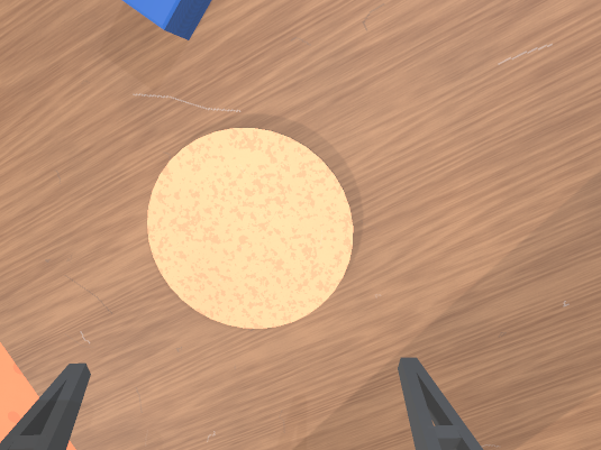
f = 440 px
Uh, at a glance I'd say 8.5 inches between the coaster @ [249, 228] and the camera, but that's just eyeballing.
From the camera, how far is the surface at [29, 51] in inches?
The depth of the surface at [29, 51] is 7.7 inches.
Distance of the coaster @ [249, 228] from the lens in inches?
The distance from the camera to the coaster @ [249, 228] is 8 inches.
